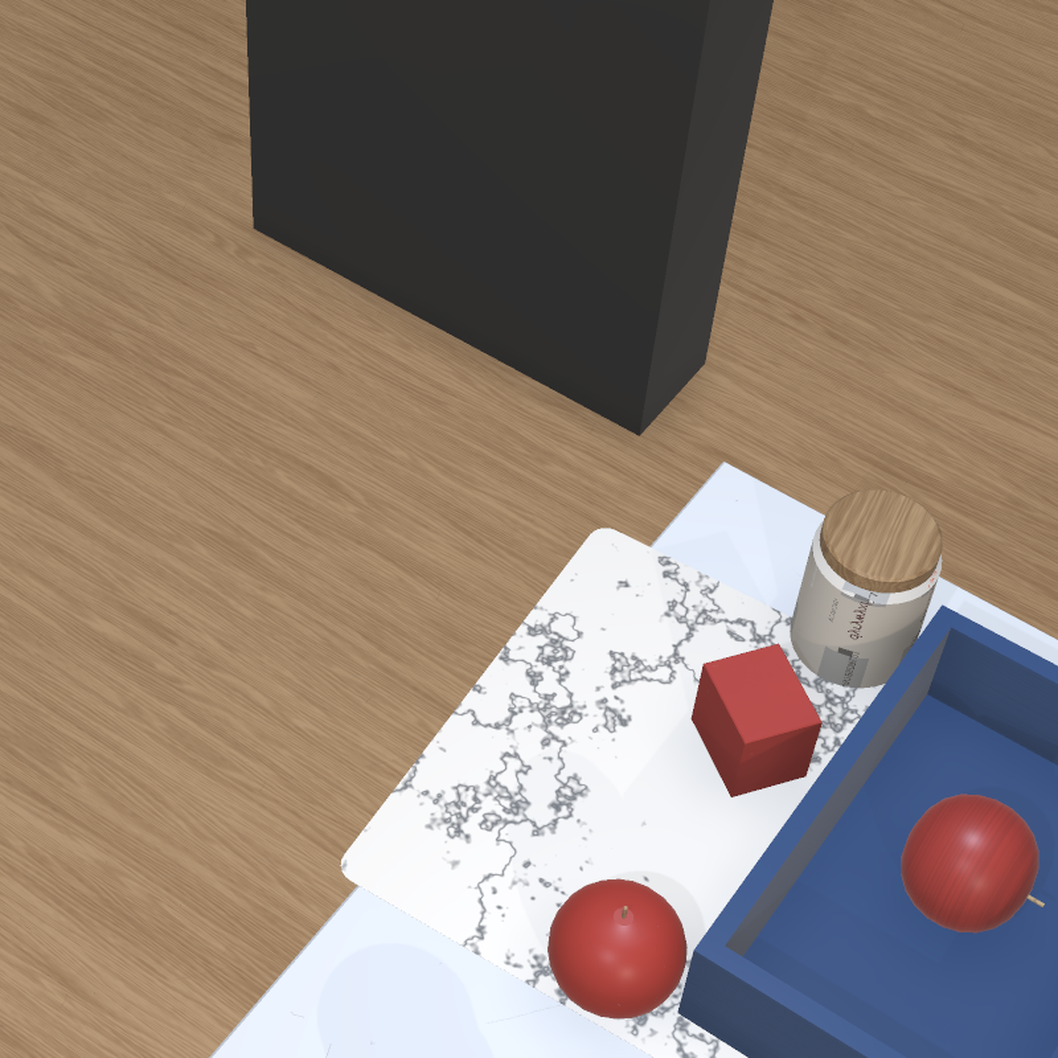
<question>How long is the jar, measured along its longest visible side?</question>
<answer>0.13 m, roughly.</answer>
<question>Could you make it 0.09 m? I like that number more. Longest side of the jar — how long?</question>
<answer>I'd put the jar at 0.13 m.</answer>
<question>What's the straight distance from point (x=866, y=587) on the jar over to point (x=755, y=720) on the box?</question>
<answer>I'd say 0.11 m.</answer>
